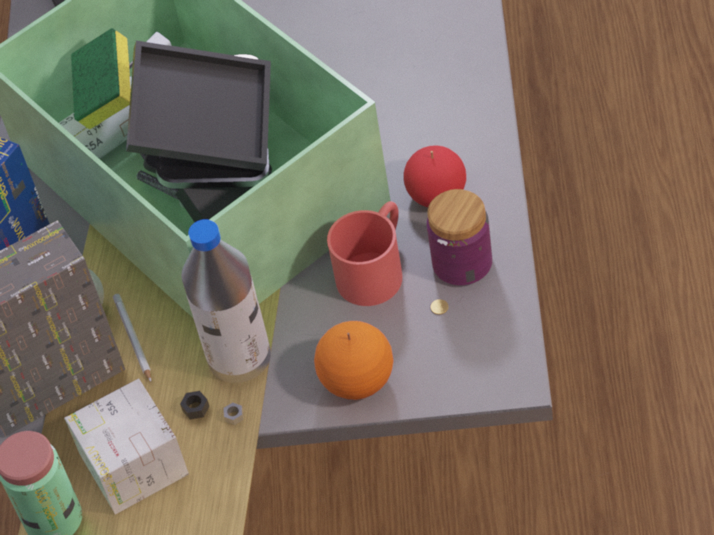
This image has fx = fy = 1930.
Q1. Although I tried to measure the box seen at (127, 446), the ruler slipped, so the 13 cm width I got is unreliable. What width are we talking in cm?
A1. Maybe 9 cm.

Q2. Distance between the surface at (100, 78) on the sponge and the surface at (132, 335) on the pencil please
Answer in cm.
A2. About 30 cm.

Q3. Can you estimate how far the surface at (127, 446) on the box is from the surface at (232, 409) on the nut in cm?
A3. Around 14 cm.

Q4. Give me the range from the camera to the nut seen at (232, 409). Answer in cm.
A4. Roughly 204 cm from the viewpoint.

